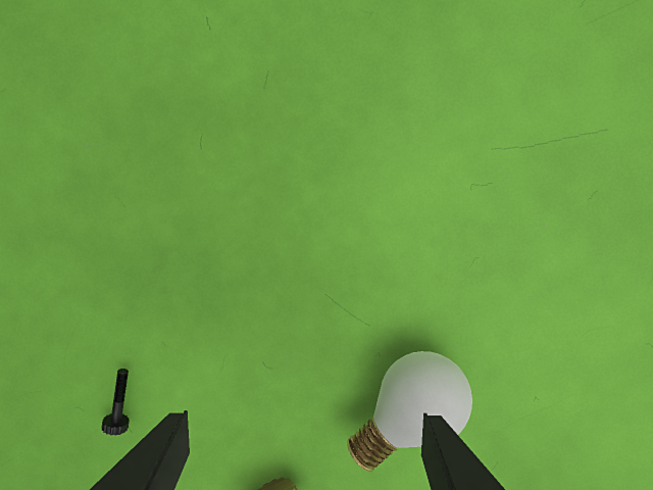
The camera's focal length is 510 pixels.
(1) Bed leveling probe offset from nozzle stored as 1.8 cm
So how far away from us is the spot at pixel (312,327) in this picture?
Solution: 18.9 cm
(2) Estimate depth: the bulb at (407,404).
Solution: 16.4 cm
